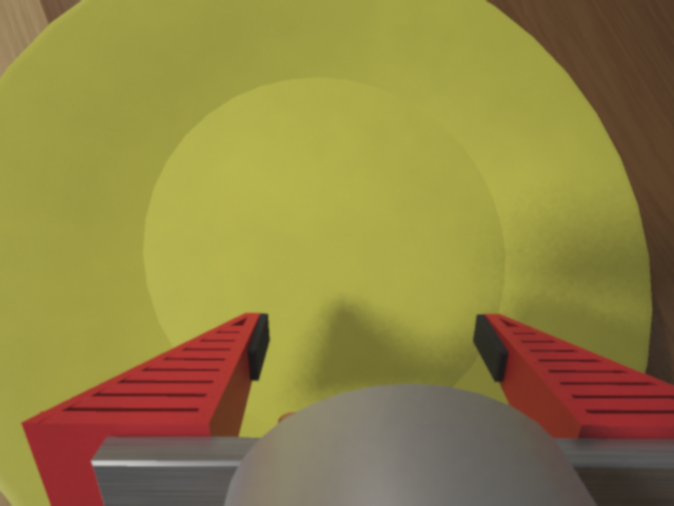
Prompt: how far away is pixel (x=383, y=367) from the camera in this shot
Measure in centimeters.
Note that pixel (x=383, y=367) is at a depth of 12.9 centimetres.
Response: 12.9

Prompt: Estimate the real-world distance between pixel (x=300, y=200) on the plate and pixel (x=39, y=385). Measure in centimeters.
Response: 8.7

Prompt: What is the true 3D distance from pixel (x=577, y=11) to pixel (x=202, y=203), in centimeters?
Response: 18.6

